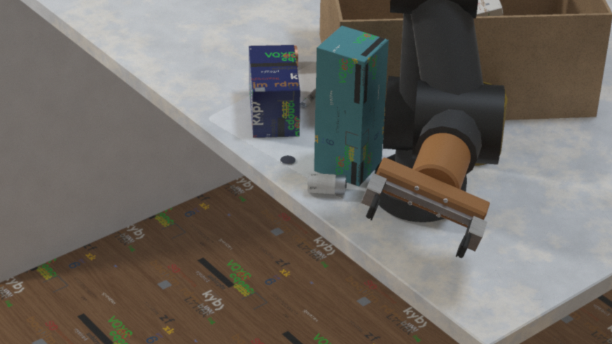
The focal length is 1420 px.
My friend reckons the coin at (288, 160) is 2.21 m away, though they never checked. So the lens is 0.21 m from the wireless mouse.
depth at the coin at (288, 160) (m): 1.95
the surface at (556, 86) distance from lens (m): 2.02
